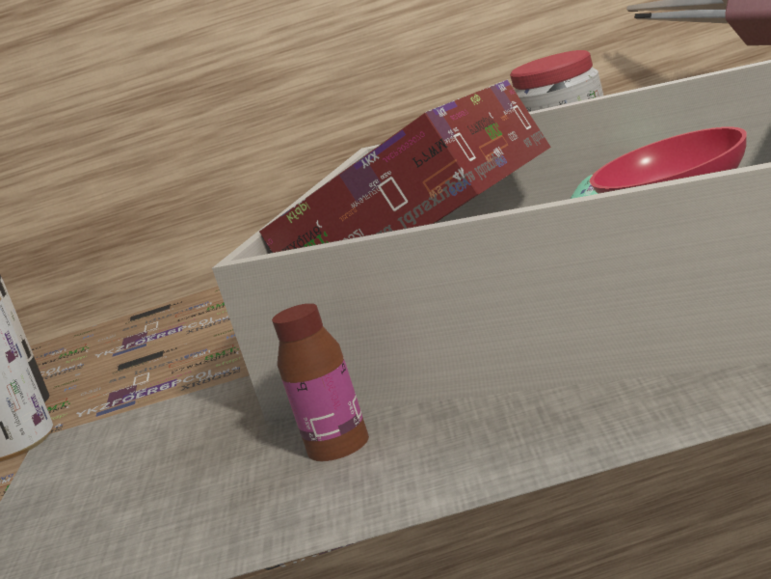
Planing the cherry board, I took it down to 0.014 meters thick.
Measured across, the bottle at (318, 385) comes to 0.041 meters.
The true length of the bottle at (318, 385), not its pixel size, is 0.101 meters.
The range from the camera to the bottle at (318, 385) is 0.742 meters.
